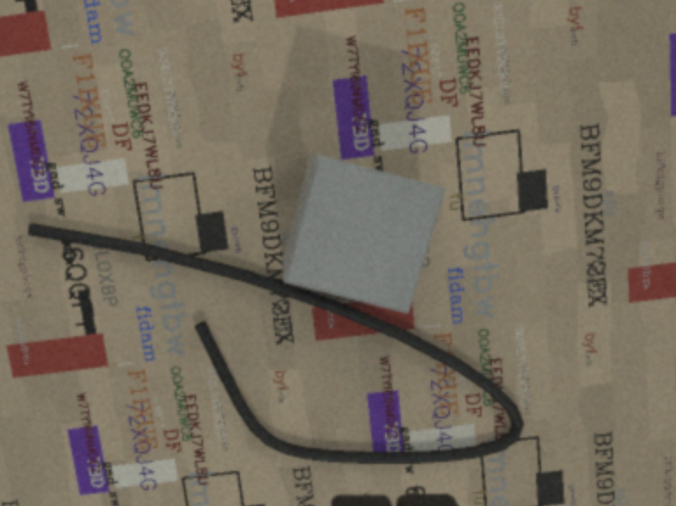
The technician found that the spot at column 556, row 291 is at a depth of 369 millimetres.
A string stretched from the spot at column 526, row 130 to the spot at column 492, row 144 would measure 17 millimetres.
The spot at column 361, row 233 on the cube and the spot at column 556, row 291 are 127 millimetres apart.
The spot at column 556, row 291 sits 369 millimetres from the camera.
